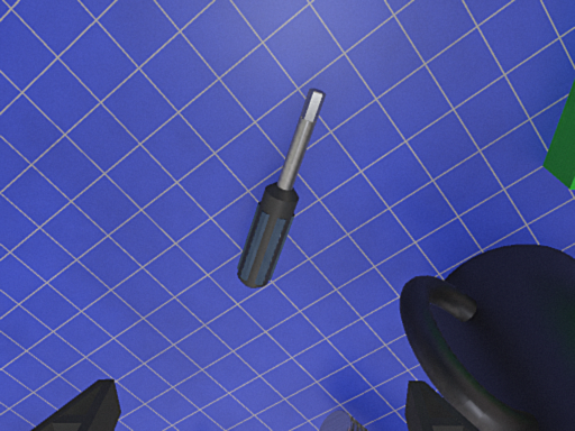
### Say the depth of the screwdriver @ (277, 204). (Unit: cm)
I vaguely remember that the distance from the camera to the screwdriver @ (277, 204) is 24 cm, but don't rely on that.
~17.6 centimetres

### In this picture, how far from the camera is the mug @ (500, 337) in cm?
~16.3 centimetres

